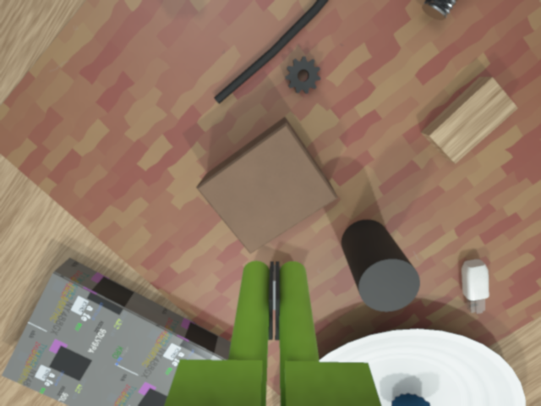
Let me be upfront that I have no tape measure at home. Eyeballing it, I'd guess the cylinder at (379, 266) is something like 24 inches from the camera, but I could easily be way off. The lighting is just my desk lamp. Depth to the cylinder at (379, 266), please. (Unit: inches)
8.7

